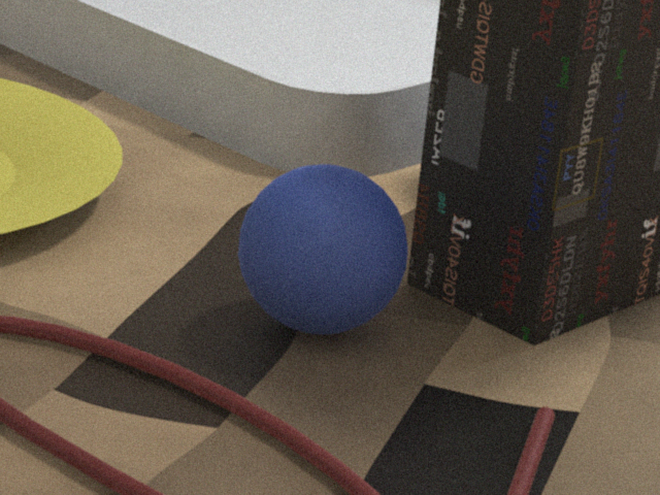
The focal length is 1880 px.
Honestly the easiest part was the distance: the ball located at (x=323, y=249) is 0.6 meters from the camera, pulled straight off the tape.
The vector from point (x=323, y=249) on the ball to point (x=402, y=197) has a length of 0.16 meters.
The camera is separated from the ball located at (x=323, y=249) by 0.6 meters.
